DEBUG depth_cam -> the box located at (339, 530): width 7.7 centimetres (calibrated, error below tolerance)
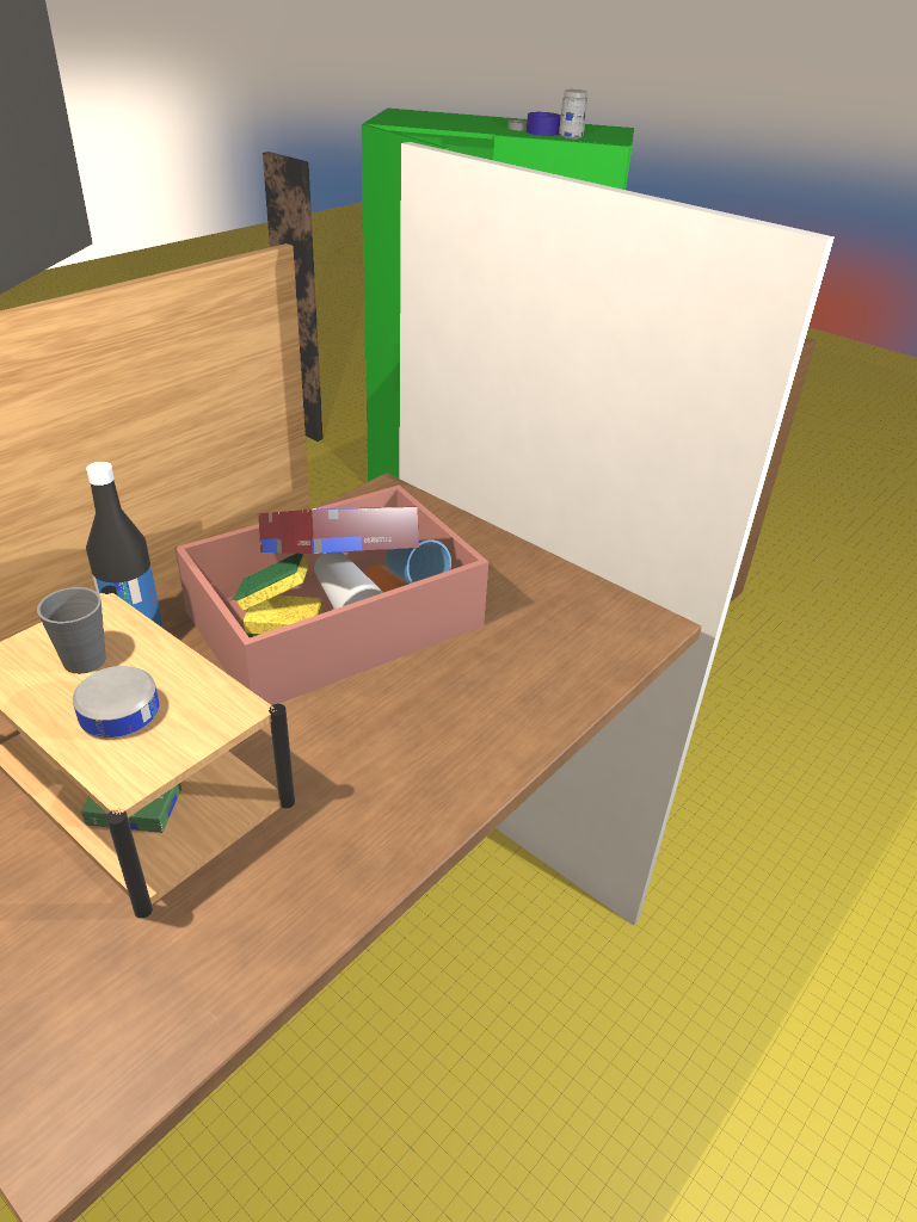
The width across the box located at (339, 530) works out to 7.7 centimetres.
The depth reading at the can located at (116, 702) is 123.1 centimetres.
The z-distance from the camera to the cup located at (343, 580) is 168.1 centimetres.
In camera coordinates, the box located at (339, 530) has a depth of 156.9 centimetres.
